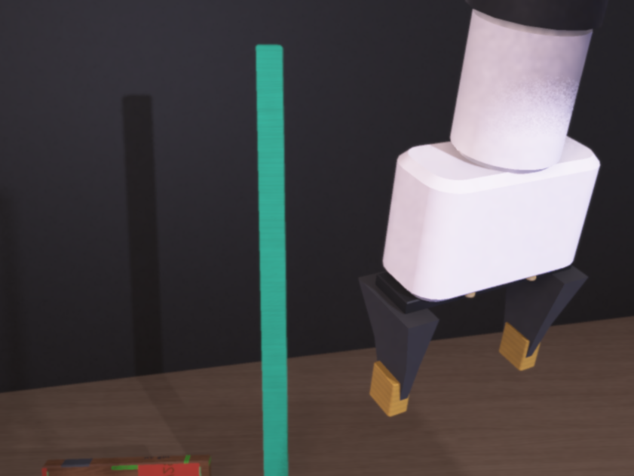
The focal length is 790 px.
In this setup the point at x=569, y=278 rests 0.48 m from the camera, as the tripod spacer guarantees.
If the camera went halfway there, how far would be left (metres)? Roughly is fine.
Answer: 0.24 m
